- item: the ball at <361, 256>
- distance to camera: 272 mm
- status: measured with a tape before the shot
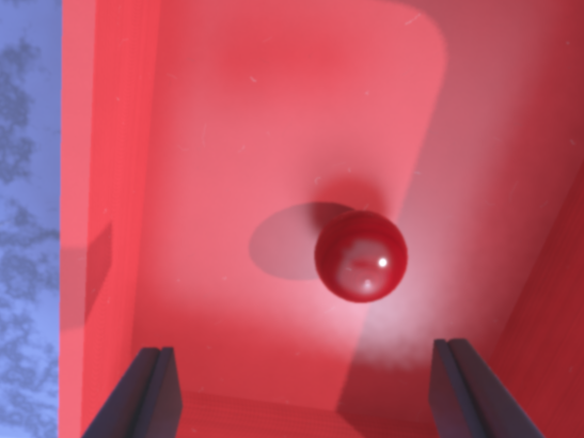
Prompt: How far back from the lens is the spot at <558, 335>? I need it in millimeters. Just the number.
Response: 299

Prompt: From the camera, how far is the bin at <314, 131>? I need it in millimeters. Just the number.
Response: 293

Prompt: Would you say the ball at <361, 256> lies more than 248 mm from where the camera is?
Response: Yep.

